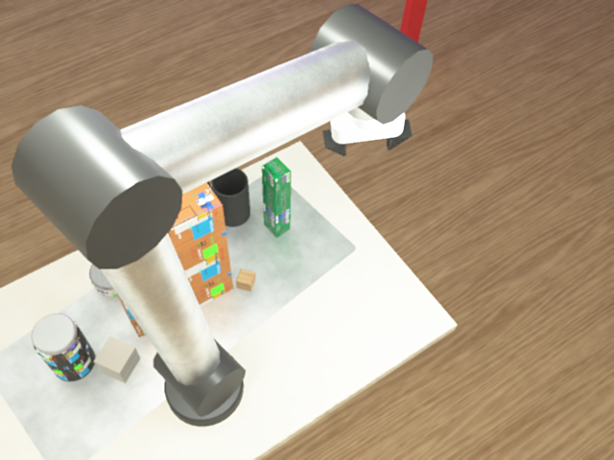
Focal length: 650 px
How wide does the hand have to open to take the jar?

7.6 centimeters.

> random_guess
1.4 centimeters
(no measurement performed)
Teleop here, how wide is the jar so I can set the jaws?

7.6 centimeters.

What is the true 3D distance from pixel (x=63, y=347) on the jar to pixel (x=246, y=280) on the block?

35.7 centimeters.

